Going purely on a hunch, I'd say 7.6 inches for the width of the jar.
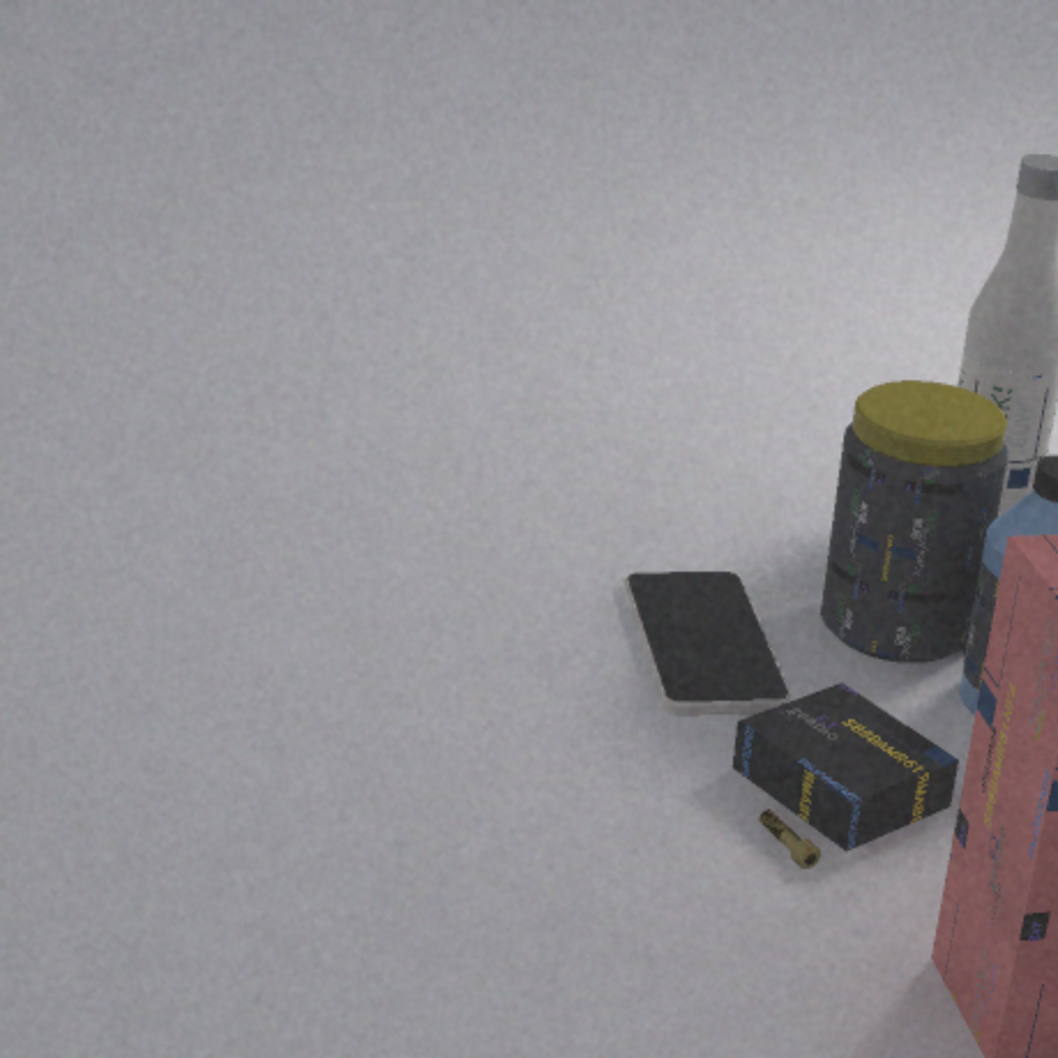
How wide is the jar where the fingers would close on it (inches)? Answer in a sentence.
The jar measures 3.2 inches across.

